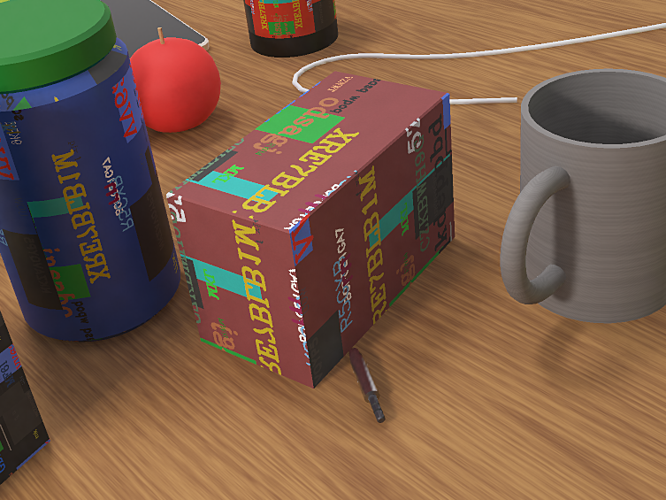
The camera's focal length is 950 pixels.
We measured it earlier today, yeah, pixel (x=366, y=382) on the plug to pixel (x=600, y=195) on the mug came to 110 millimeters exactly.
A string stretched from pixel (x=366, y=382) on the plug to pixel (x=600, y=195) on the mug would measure 110 millimeters.
